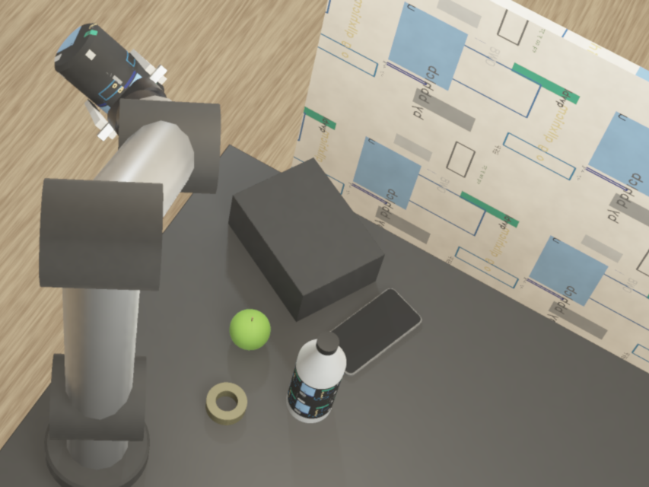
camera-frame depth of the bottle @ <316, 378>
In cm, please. about 199cm
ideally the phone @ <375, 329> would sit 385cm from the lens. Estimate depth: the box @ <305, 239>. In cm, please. about 217cm
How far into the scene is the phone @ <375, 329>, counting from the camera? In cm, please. about 219cm
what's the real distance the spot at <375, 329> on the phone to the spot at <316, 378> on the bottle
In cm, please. about 23cm
